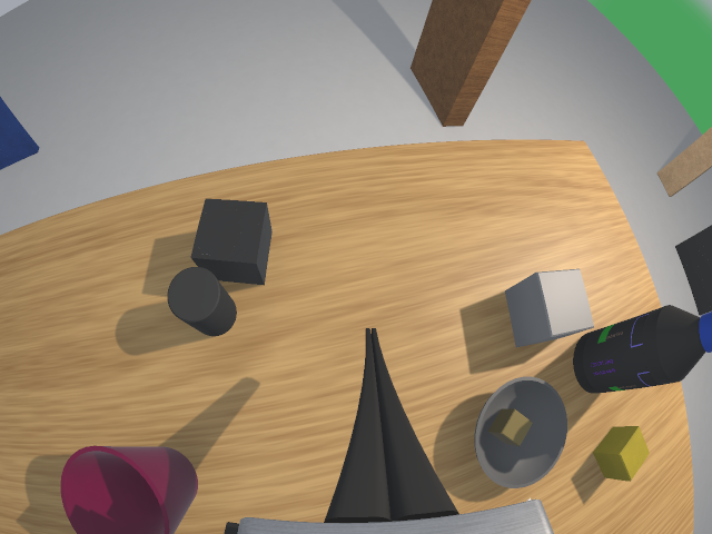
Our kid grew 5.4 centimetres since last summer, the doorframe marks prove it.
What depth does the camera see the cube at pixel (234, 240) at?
The camera sees the cube at pixel (234, 240) at a depth of 23.1 centimetres.
